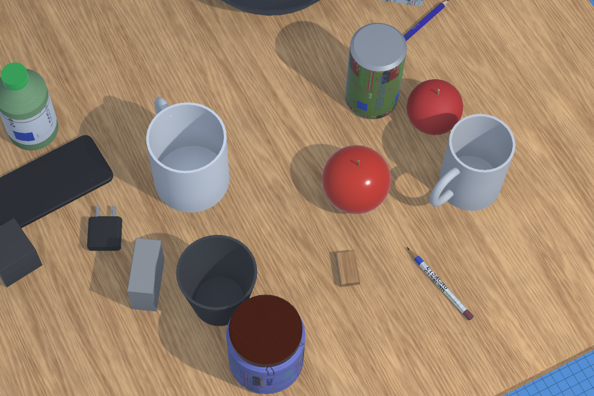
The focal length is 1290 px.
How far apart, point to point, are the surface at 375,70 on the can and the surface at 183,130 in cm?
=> 24 cm
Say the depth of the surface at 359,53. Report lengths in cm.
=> 149 cm
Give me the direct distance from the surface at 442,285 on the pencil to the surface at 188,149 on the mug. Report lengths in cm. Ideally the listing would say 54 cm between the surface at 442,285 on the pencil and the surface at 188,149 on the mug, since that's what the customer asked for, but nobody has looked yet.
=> 35 cm
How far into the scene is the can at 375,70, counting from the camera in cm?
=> 148 cm
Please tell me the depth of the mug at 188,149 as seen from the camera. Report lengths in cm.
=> 157 cm
